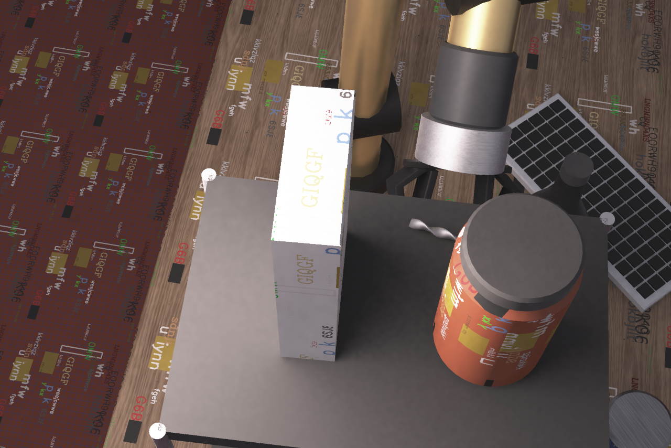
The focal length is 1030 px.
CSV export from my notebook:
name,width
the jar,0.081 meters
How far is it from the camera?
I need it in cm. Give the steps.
Physical size ≈ 8.1 cm (from the question)
Endpoints: (450, 258), (561, 320)
Size in the image = sqrt((561 - 450)^2 + (320 - 258)^2) = 127 px
Depth = focal length * physical size / size in the image = 1030 * 8.1 / 127 = 65.7 cm
